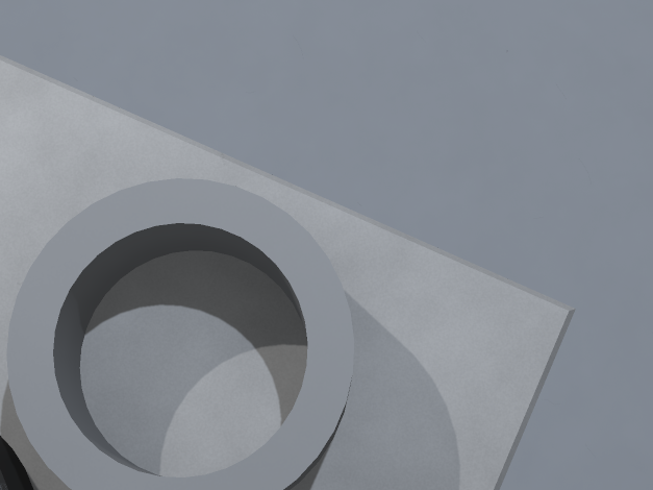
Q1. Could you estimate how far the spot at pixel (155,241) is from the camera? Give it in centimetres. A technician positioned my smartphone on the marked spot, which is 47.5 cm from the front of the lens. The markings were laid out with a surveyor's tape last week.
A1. 46.3 cm

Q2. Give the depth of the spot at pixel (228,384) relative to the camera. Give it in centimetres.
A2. 48.1 cm

